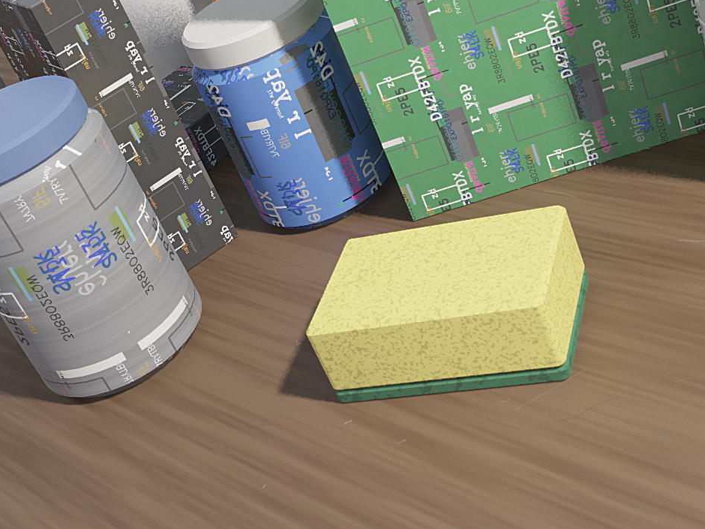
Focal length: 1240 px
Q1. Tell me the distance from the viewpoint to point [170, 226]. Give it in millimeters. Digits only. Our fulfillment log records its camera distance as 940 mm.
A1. 940

